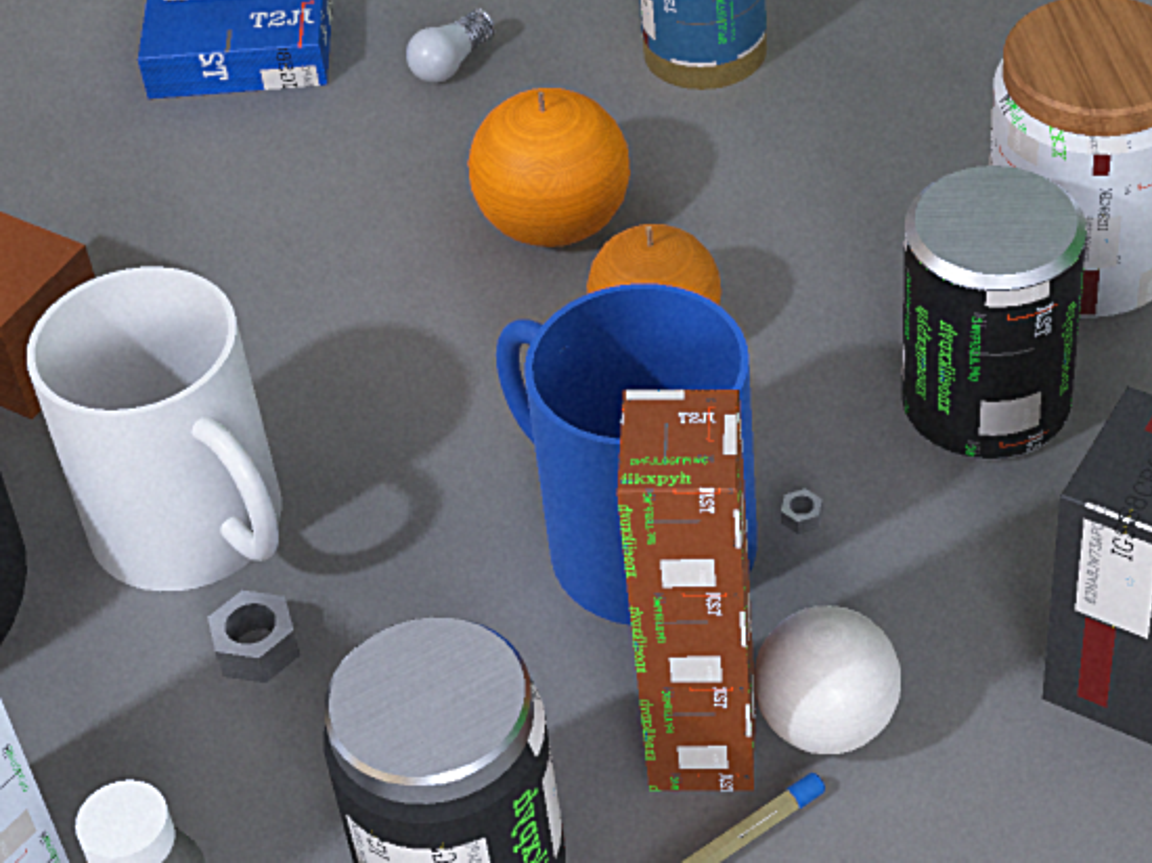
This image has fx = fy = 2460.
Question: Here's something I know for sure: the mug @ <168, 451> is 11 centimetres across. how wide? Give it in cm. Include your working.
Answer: Real size = 11.0 cm (from the question)
No estimate is needed, so the answer is 11.0 cm.
